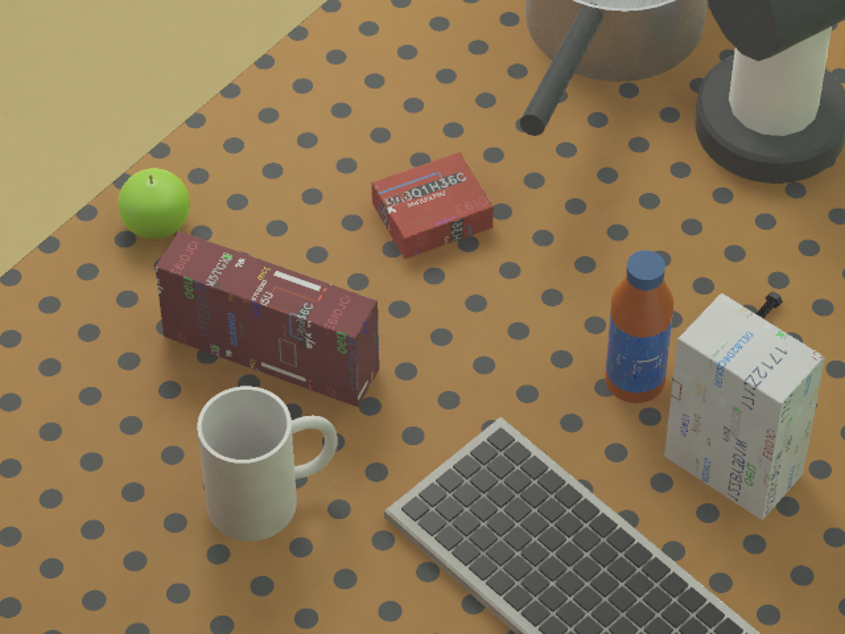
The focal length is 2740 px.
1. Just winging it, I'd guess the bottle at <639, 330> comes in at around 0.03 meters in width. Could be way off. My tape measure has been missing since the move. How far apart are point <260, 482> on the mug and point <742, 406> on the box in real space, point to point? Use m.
Estimated: 0.37 meters.
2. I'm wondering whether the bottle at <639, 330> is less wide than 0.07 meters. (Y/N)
Y.
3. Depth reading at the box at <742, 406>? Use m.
It's roughly 2.09 meters from the lens.
